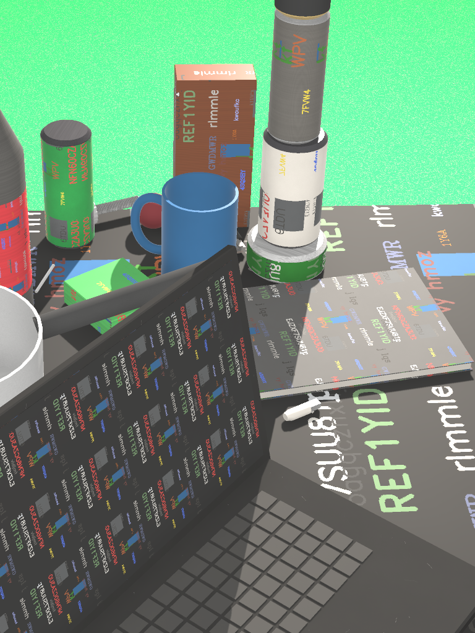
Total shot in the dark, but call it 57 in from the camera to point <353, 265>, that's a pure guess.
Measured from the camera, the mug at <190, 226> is 52 in away.
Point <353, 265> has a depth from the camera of 56 in.
